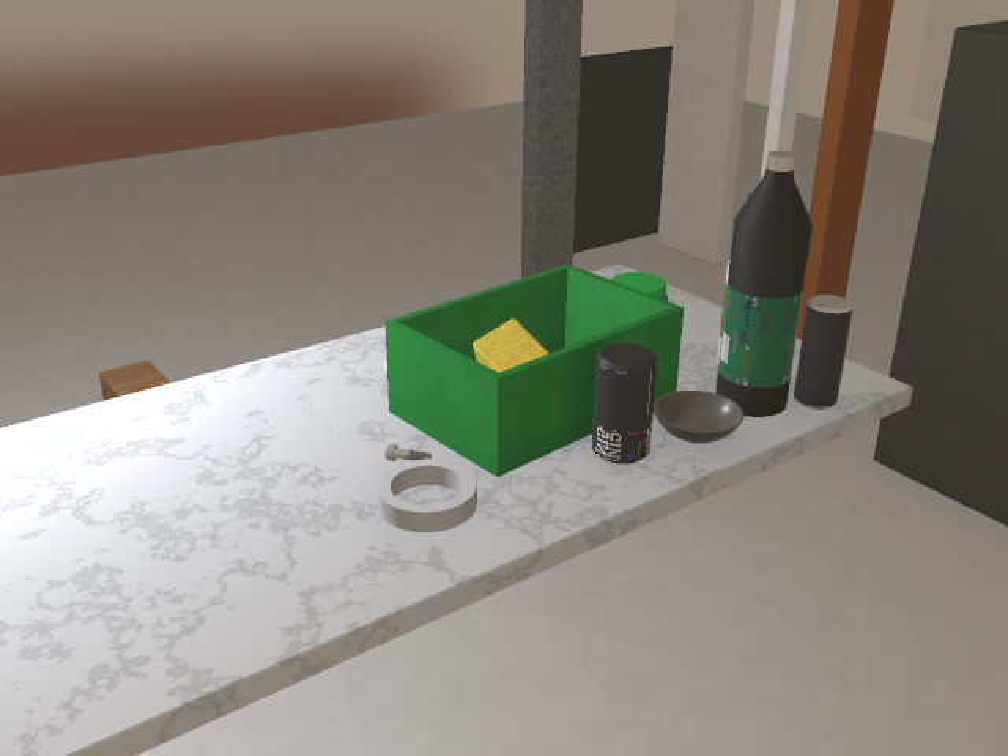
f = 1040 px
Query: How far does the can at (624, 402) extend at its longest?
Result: Around 133 millimeters
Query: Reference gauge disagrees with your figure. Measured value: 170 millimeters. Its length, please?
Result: 170 millimeters
